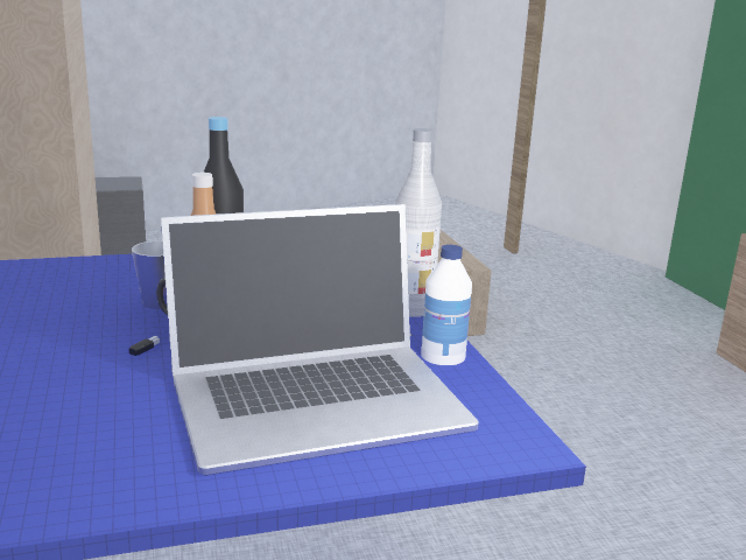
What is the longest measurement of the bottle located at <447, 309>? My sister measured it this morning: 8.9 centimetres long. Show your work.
Real size ≈ 8.9 cm (your figure)
So the length is 8.9 cm.
